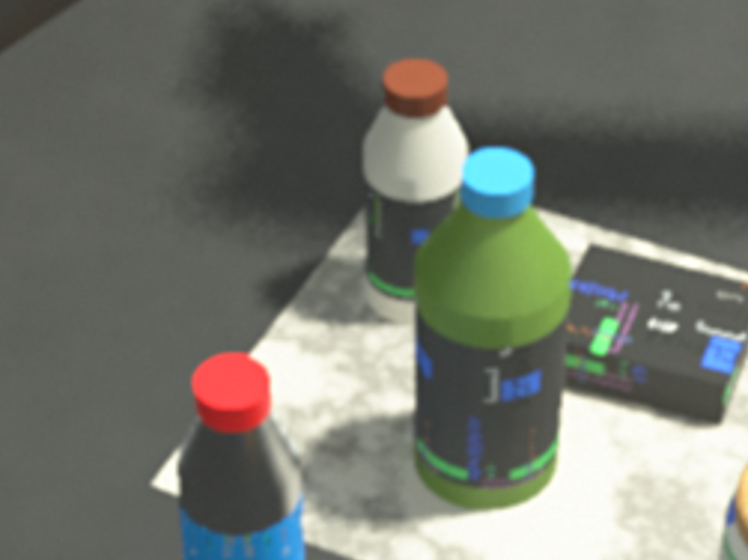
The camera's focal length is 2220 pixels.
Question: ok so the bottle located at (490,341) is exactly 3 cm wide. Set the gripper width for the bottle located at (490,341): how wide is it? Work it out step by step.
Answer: Actual span = 3.0 cm (given)
There's nothing to calculate: the width is 3.0 cm.
